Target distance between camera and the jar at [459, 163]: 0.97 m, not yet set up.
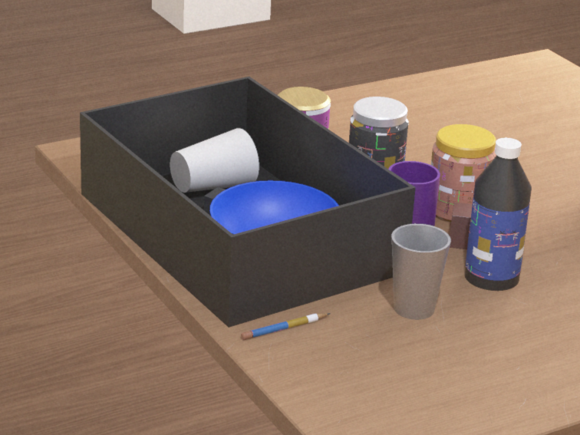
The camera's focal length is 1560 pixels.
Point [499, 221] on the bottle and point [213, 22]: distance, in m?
2.97 m
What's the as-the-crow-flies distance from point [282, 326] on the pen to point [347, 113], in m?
0.63 m
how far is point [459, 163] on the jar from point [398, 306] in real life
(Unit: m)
0.26 m
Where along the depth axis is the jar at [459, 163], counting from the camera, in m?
2.02 m
